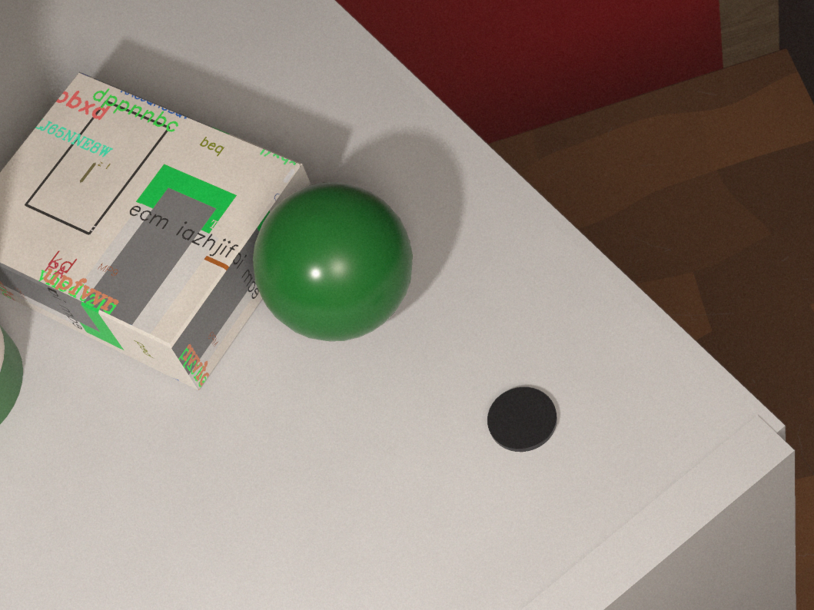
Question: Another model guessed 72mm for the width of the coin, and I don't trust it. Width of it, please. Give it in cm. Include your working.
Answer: Depth ≈ 49.7 cm
Opposite edges: (487, 419), (556, 419)
Size in pixels = 556 - 487 = 69 px
Focal length ≈ 1740 px
Real size = depth · size in pixels / focal length = 49.7 · 69 / 1740 = 2.0 cm
